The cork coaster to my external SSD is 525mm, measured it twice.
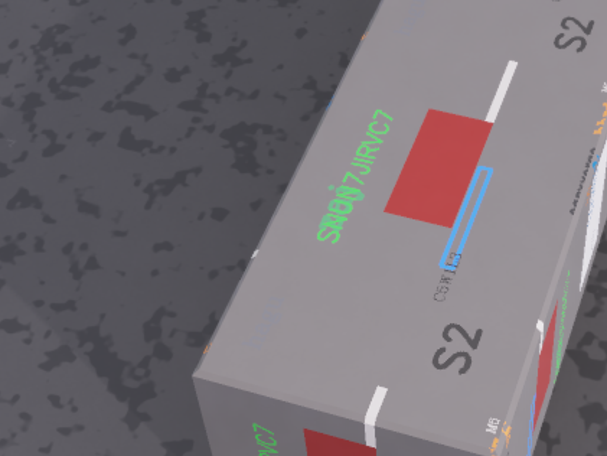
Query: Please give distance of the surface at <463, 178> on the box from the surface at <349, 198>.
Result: I get 18mm.
